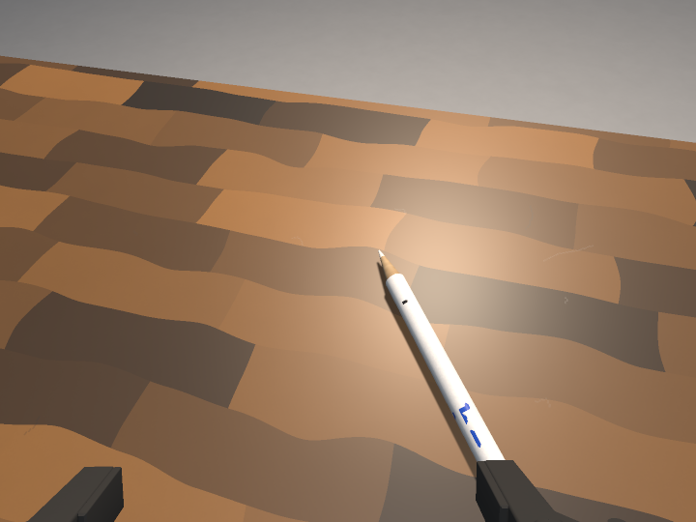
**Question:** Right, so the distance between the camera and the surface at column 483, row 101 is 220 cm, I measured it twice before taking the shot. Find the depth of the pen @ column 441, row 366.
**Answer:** 27.1 cm.

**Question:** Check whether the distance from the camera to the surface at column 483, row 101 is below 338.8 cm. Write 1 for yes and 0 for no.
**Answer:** 1

